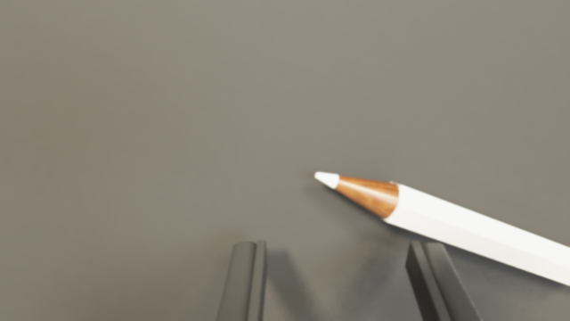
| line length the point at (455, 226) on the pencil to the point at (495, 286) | 43 mm |
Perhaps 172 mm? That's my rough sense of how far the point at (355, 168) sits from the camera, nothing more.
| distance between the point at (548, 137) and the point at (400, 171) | 34 mm |
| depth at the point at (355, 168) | 92 mm |
